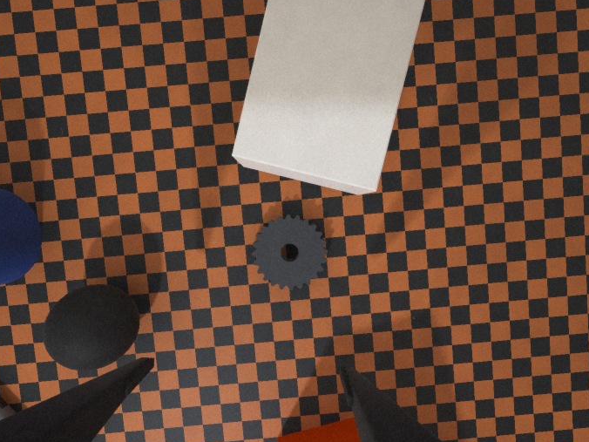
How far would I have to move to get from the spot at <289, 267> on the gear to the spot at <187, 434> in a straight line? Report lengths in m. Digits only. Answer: 0.121
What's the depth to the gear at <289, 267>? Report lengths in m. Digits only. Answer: 0.177
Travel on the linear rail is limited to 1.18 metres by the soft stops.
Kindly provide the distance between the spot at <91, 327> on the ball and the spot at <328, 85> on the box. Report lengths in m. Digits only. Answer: 0.156
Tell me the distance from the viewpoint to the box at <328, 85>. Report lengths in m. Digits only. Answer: 0.145
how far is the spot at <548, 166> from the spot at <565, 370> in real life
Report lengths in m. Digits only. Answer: 0.124
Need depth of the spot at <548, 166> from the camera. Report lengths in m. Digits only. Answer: 0.188
